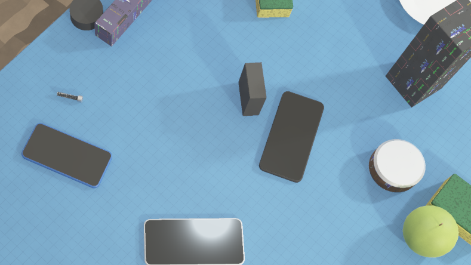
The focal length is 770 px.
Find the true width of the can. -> 0.09 m
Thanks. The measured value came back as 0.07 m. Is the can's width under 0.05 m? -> no
